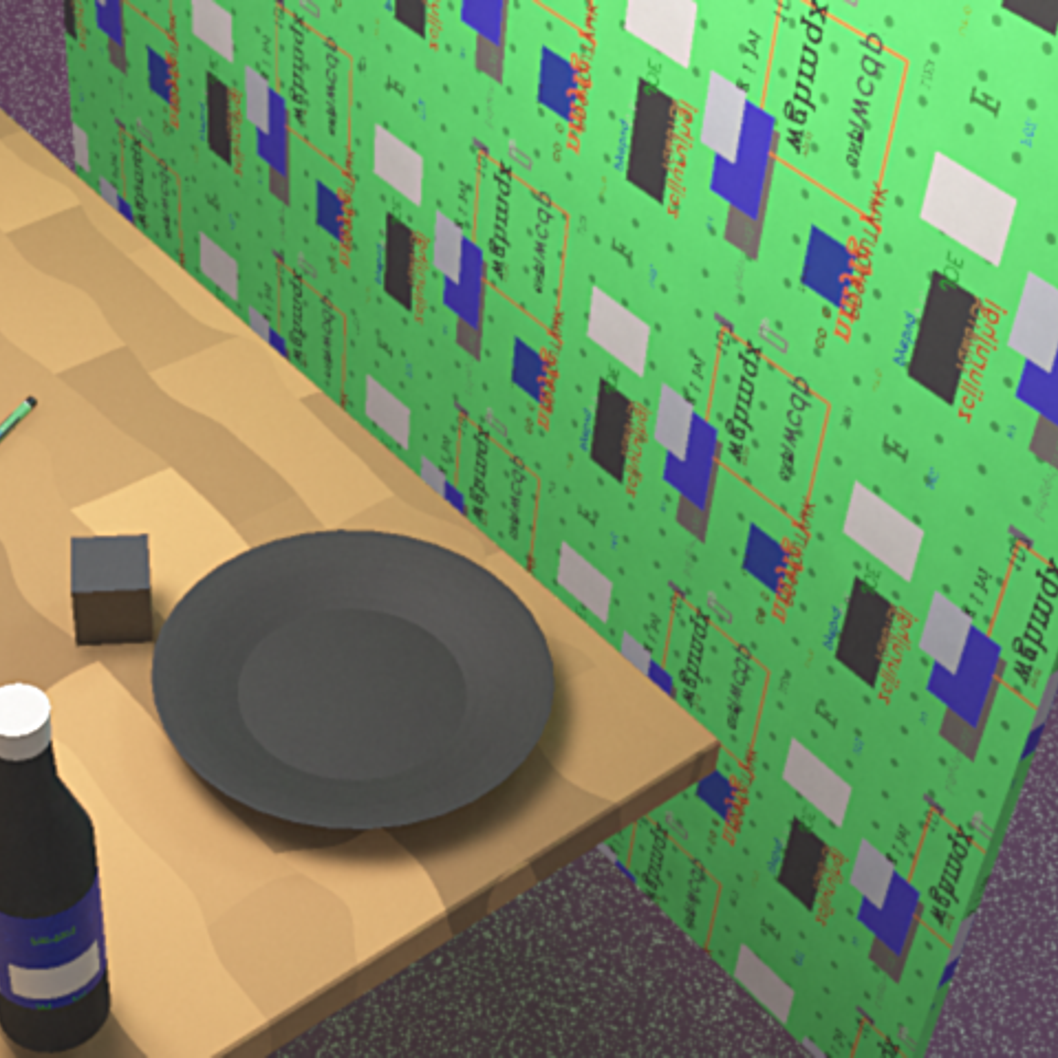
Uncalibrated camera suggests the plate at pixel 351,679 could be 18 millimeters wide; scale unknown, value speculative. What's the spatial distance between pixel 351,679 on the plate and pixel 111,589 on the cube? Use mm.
152 millimeters
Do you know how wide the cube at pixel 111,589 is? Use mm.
47 millimeters
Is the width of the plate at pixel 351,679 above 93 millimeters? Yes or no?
yes
